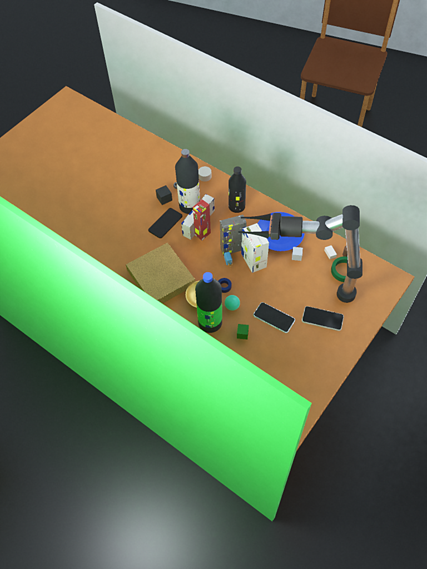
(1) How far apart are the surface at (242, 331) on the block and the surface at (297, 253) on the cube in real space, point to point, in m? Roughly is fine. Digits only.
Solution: 0.4
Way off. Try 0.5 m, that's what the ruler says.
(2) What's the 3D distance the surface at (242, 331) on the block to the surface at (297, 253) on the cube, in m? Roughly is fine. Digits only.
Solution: 0.5
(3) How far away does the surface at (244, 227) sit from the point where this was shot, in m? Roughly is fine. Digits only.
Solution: 2.8
